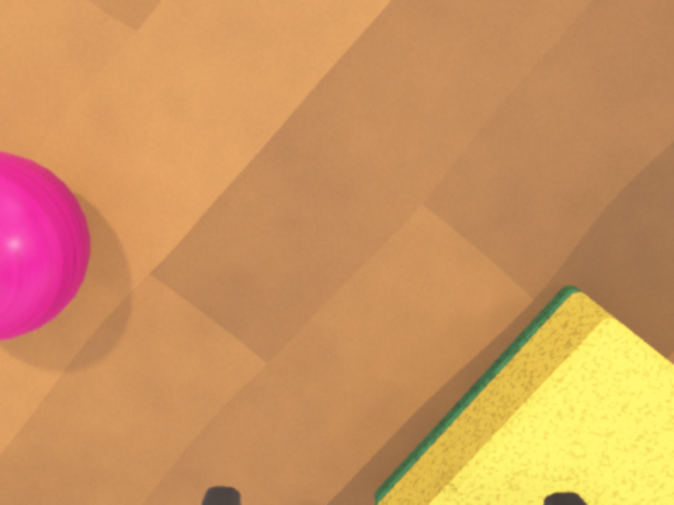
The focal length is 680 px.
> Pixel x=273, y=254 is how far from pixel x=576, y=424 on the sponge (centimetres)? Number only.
9.8
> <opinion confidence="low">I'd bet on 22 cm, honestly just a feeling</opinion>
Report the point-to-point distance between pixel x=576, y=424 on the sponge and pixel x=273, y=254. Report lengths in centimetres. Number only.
9.8
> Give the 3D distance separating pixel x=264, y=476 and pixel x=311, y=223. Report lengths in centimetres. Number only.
8.7
